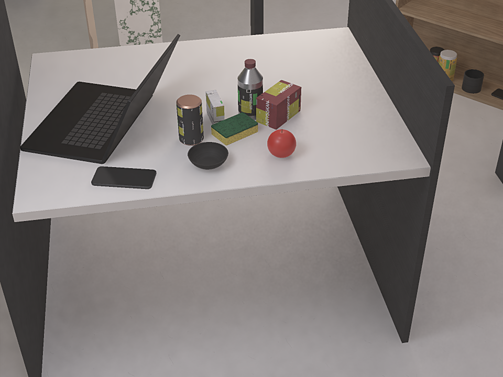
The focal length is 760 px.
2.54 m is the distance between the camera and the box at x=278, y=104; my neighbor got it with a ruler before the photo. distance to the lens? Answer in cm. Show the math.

Depth = 254.0 cm (from the question)
Answer: 254.0 cm
